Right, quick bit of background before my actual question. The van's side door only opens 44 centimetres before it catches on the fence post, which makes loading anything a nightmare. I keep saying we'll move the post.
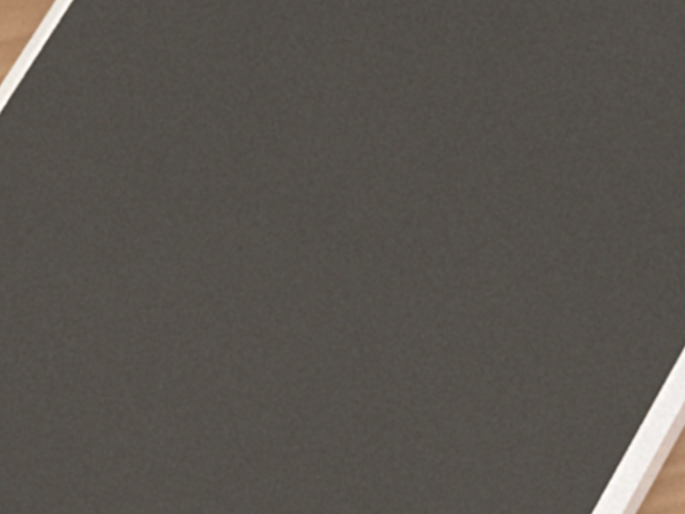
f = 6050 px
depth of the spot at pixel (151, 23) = 59 centimetres.
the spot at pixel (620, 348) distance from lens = 56.8 centimetres.
